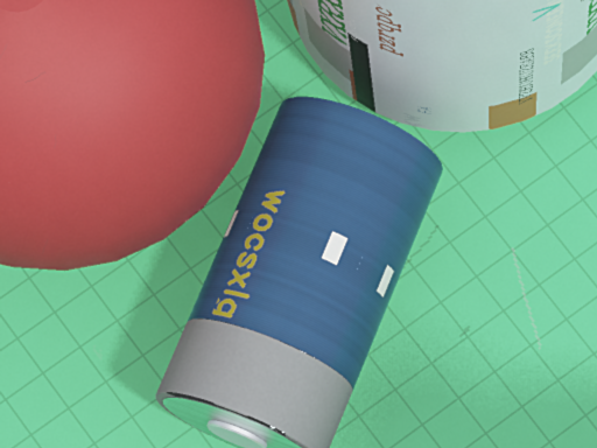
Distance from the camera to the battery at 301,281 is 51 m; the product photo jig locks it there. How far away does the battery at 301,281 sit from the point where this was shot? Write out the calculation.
51 m can't be right, so I'll go by the picture.
Real span ≈ 3.2 cm
Edges: (221, 244), (384, 314)
Apparent span = √((384 - 221)² + (314 - 244)²) = 177 px
Focal length ≈ 2770 px
Depth = focal length × real span / apparent span = 2770 × 3.2 / 177 = 50.1 cm
